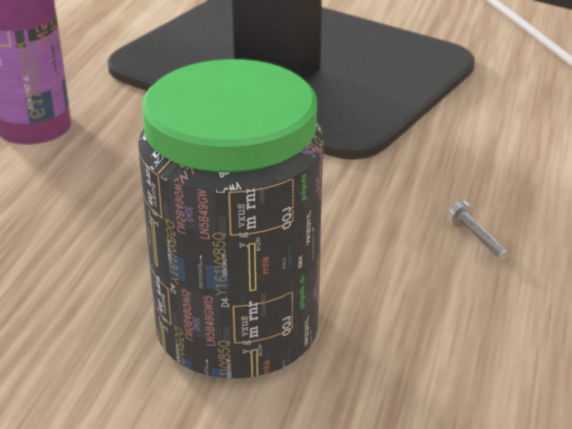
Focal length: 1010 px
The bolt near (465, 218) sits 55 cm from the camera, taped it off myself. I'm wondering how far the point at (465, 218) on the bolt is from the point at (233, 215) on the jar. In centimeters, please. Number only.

18.9

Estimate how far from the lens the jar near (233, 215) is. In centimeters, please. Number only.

40.2

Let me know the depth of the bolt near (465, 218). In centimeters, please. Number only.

55

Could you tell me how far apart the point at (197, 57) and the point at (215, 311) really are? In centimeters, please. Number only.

31.3

